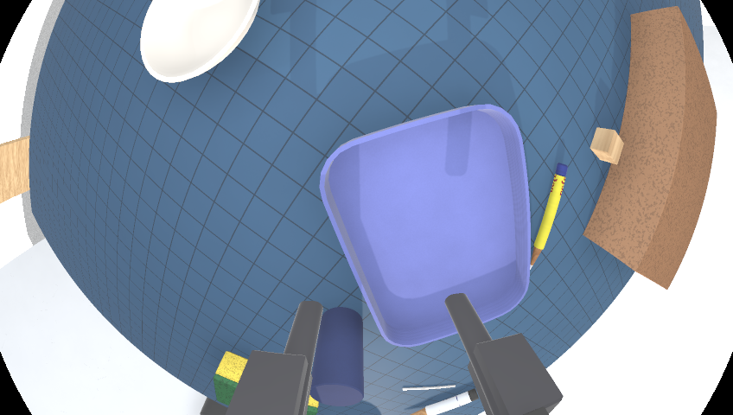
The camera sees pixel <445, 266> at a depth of 0.16 m.
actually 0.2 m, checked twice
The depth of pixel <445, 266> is 0.2 m.
